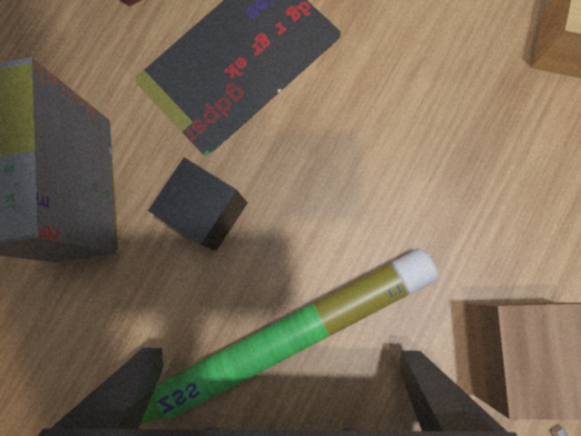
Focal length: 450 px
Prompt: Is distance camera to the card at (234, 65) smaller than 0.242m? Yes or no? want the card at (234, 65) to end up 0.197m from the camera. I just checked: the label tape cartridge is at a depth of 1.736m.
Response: Yes.

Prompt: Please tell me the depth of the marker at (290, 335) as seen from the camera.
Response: Roughly 0.172m.

